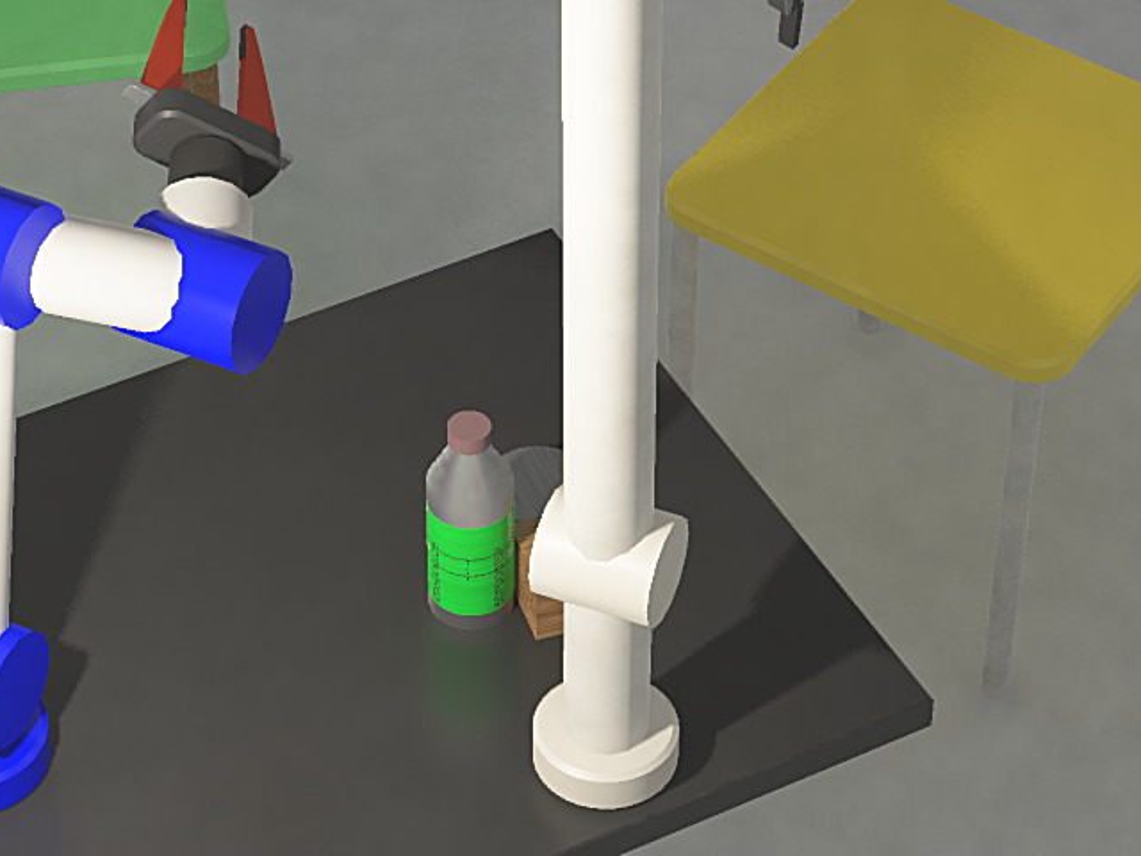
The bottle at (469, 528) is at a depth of 2.87 meters.
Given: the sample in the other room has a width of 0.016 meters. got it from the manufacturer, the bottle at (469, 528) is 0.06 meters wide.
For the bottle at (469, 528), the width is 0.06 meters.
